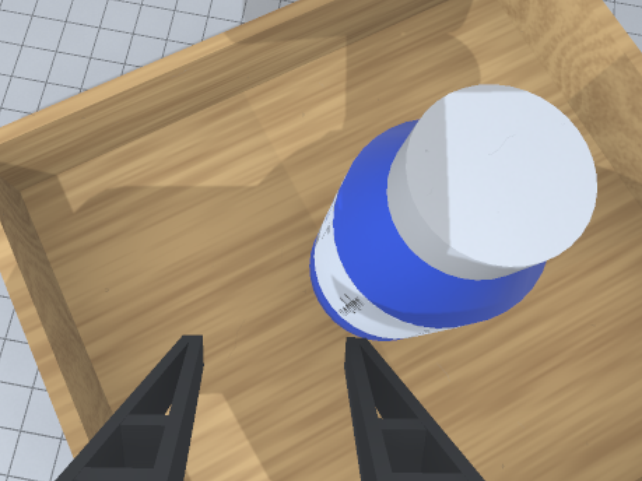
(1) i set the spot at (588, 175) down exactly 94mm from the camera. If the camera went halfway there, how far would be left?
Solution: 47mm.
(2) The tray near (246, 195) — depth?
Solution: Roughly 178mm.
